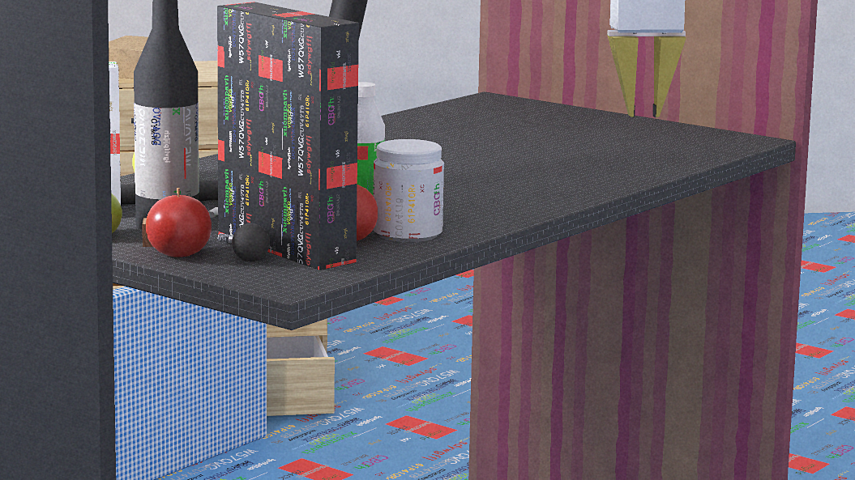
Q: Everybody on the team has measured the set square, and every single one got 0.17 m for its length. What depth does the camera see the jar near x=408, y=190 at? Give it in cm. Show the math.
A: True span: about 12.0 cm
Edges: (407, 241), (409, 139)
Span in the image = sqrt((409 - 407)^2 + (241 - 139)^2) = 102 px
Focal length: about 2090 px
Depth = focal length * true span / span in the image = 2090 * 12.0 / 102 = 245.9 cm
